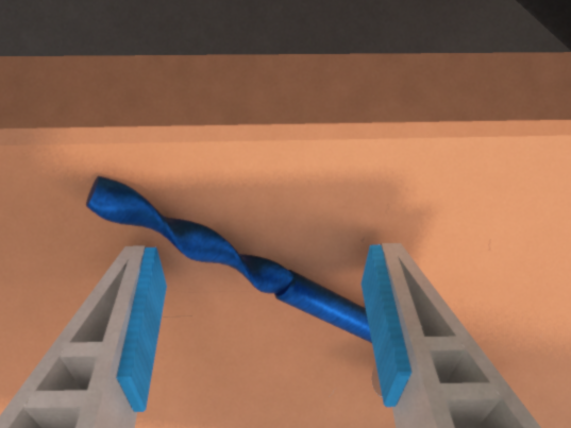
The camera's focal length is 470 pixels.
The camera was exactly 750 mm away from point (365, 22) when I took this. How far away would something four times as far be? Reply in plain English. It works out to 3000 mm.
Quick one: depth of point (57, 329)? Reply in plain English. The distance from the camera to point (57, 329) is 104 mm.
